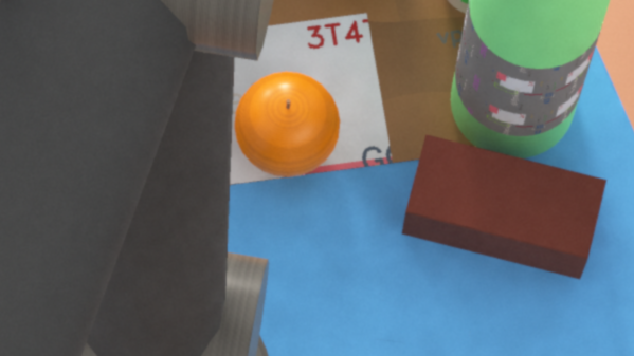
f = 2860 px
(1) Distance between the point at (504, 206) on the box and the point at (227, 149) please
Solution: approximately 40.7 cm
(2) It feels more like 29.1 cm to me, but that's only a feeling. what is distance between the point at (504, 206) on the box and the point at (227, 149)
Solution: approximately 40.7 cm
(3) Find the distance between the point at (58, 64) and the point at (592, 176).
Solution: approximately 66.6 cm
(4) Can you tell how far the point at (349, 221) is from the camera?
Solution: approximately 173.1 cm
